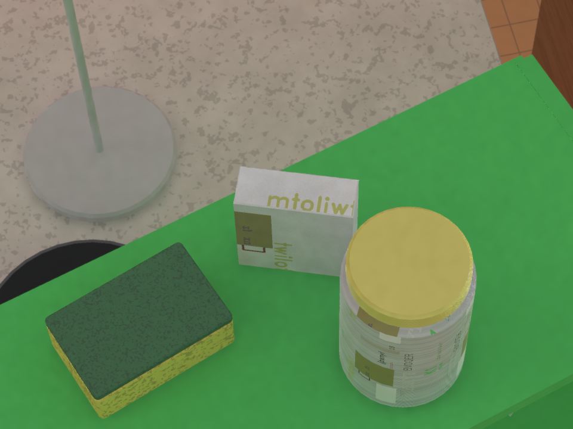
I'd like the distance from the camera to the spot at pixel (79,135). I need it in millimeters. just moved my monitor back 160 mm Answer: 1811 mm.
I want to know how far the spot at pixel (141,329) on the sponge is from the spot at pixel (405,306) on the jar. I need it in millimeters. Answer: 187 mm.
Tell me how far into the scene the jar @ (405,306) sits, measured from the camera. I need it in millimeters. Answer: 1034 mm.
